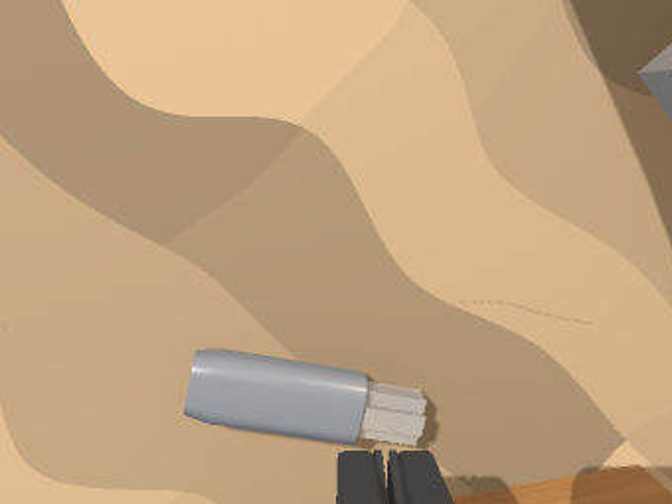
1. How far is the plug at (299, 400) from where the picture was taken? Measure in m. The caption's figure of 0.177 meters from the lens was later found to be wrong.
0.162 meters
